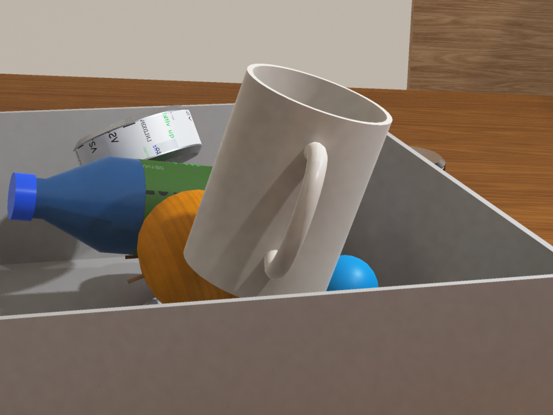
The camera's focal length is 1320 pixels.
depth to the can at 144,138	34.5 inches
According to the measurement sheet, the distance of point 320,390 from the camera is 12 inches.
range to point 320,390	12 inches
